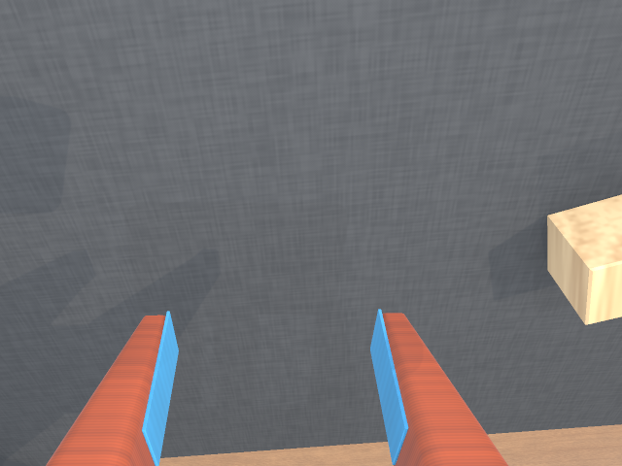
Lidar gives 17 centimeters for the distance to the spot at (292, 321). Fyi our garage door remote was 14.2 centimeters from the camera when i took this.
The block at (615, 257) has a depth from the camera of 13.1 centimeters.
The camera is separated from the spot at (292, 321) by 17 centimeters.
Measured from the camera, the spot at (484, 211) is 14.6 centimeters away.
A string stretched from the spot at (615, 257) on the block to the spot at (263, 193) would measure 9.4 centimeters.
